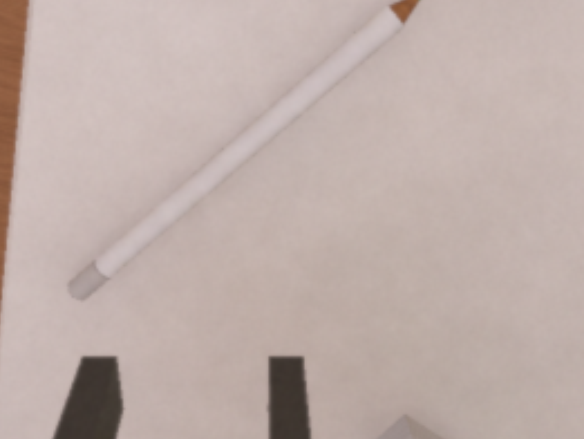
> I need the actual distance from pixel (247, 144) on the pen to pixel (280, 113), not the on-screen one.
0.014 m
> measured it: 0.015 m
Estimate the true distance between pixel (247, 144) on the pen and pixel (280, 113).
0.015 m
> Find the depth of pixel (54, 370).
0.262 m
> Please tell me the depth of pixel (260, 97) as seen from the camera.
0.22 m
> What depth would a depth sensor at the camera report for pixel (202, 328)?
0.258 m
